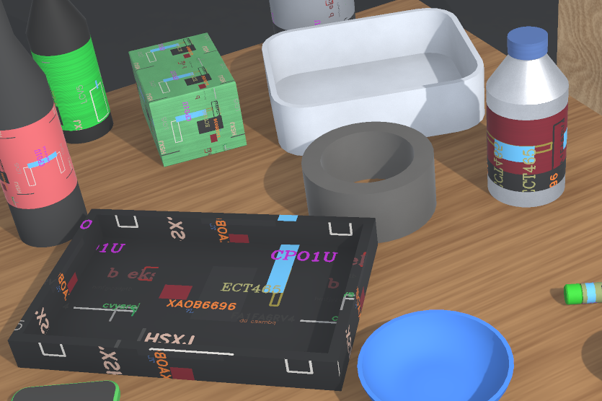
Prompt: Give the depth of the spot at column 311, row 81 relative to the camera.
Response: 40.3 in.

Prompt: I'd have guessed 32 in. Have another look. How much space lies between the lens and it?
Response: 40.3 in.

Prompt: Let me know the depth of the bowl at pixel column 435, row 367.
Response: 26.6 in.

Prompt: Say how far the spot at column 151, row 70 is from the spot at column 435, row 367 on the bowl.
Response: 16.6 in.

